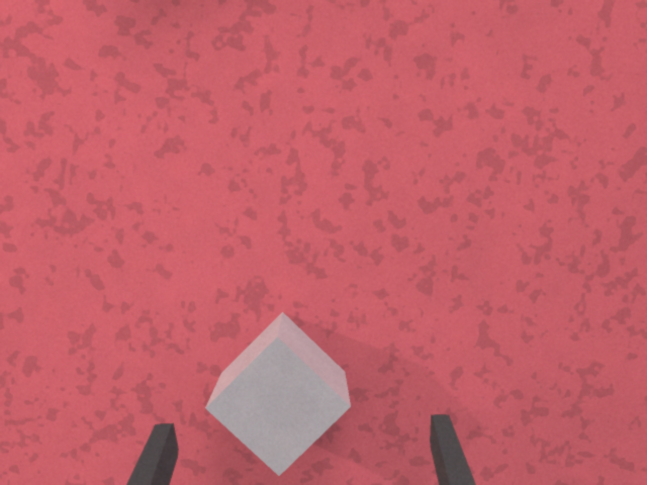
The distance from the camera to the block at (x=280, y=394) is 19.9 cm.
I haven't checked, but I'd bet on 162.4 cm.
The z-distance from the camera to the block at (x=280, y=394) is 19.9 cm.
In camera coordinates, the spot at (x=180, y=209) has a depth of 22.7 cm.
